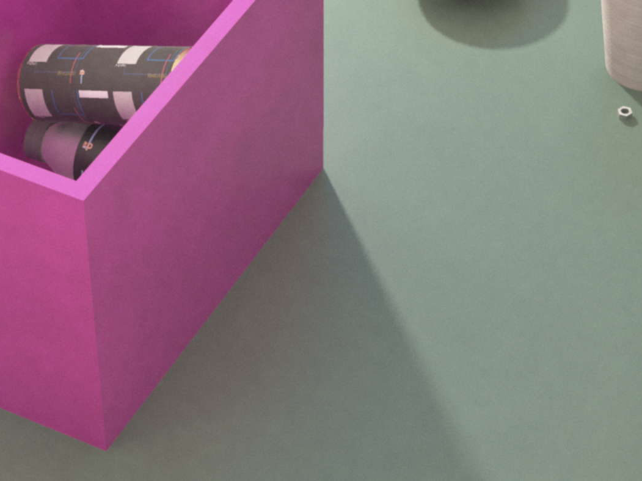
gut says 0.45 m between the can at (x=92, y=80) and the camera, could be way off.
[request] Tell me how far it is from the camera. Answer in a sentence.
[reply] The depth is 1.63 m.
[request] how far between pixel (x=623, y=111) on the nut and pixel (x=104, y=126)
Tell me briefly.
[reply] Straight line: 0.39 m.
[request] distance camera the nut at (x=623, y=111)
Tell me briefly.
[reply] Around 1.8 m.
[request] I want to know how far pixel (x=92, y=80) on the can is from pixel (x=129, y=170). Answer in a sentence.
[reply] The distance is about 0.19 m.
